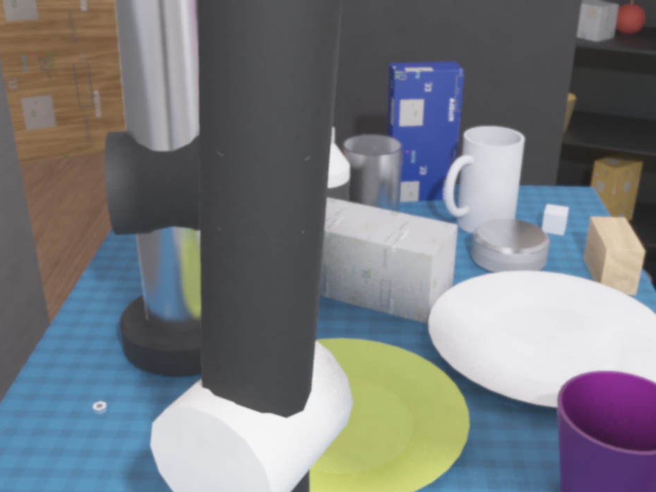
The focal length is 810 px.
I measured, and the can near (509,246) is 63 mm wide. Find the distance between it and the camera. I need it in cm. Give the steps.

Real size ~ 6.3 cm (from the question)
Edges: (472, 246), (547, 246)
Size in the image = 547 - 472 = 75 px
Depth = focal length * real size / size in the image = 810 * 6.3 / 75 = 68.0 cm
